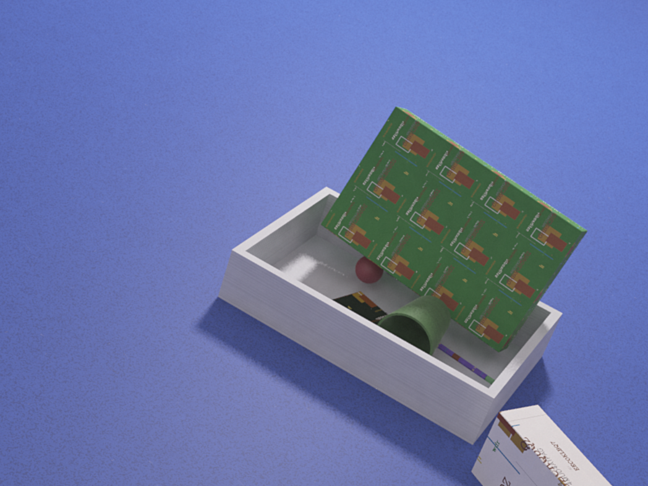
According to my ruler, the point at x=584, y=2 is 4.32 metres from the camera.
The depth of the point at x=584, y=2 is 4.32 metres.
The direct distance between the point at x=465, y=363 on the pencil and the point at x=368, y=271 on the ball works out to 0.26 metres.
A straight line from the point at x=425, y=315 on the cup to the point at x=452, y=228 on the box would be 0.19 metres long.
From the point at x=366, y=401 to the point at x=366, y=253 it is 0.34 metres.
